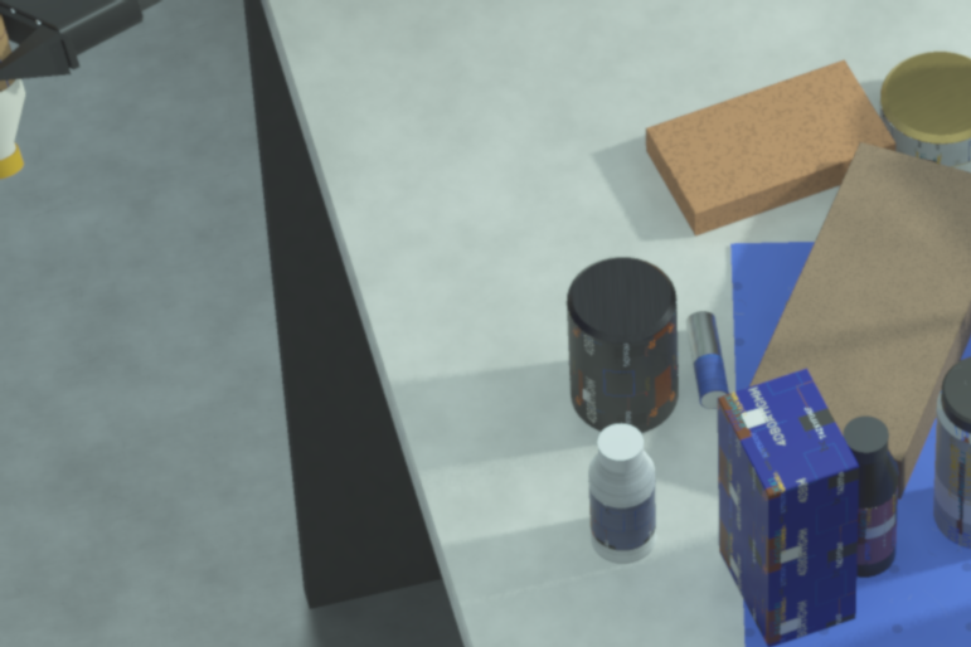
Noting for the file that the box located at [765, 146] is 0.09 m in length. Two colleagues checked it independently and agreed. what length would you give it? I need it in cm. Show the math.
Physical size ≈ 9.0 cm (from the question)
No estimate is needed, so the answer is 9.0 cm.
